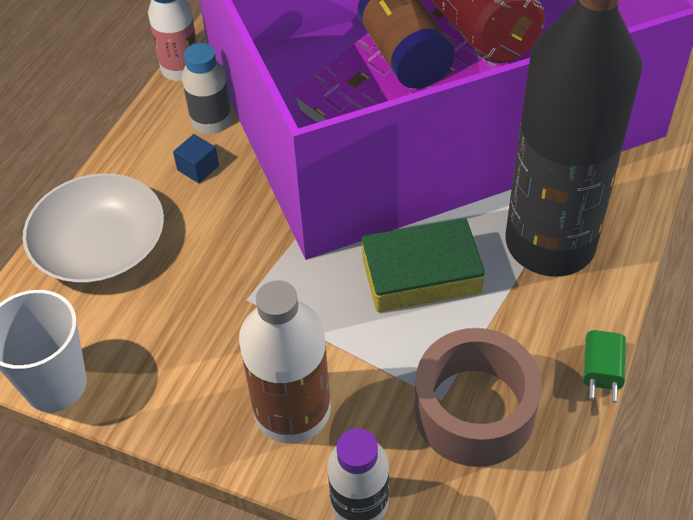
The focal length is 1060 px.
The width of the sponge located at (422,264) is 2.8 inches.
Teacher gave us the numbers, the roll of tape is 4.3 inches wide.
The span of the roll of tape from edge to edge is 4.3 inches.
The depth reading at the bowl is 43.7 inches.
